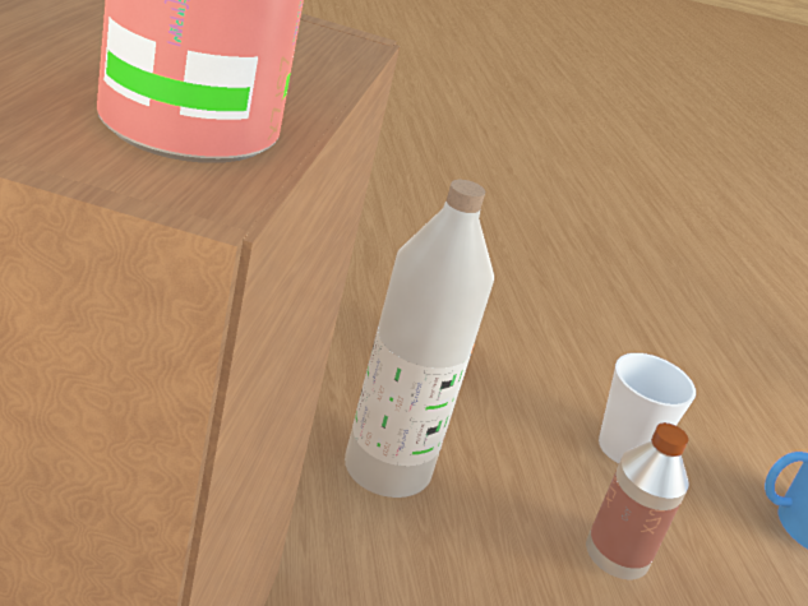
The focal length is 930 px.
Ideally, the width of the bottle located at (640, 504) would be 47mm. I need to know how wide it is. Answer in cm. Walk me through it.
Depth ≈ 83.9 cm
Edge pixels: (610, 484), (675, 515)
Size in the image = √((675 − 610)² + (515 − 484)²) = 72 px
True size = depth × size in the image / focal length = 83.9 × 72 / 930 = 6.5 cm
